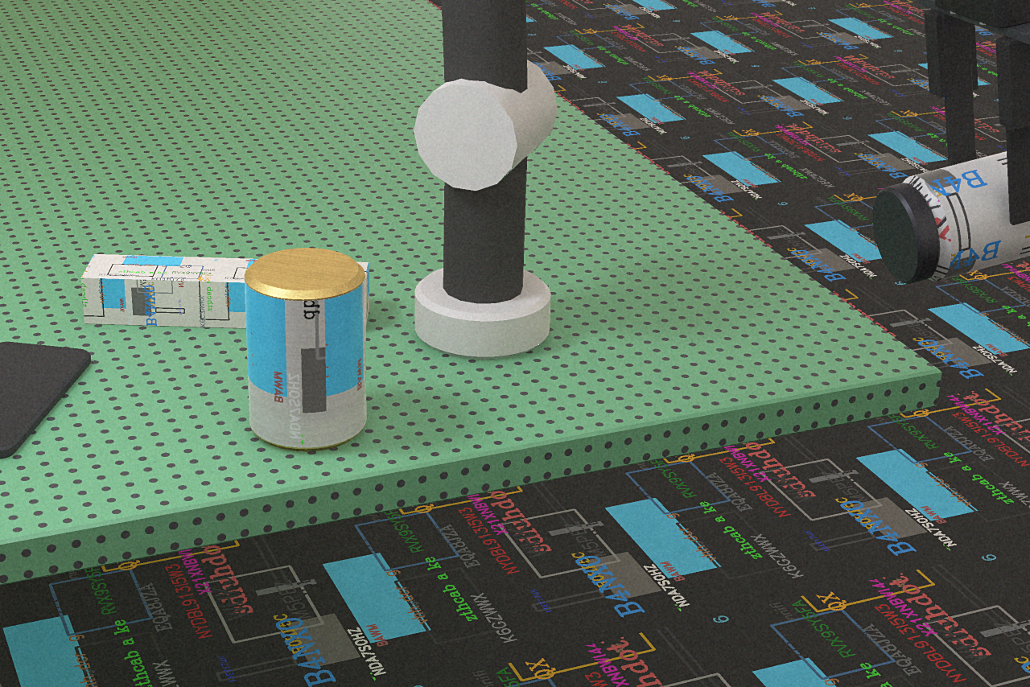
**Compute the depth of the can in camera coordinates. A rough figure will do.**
112 centimetres

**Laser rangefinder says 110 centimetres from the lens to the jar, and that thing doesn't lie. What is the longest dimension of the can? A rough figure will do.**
13 centimetres

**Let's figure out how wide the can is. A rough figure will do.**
7 centimetres

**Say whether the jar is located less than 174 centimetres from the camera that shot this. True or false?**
true

